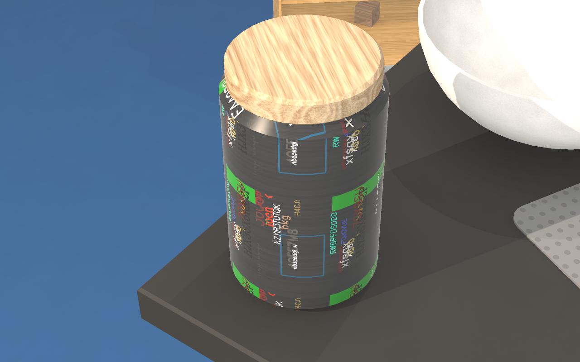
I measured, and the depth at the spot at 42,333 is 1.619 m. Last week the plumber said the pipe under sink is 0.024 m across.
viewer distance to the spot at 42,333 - 1.619 m
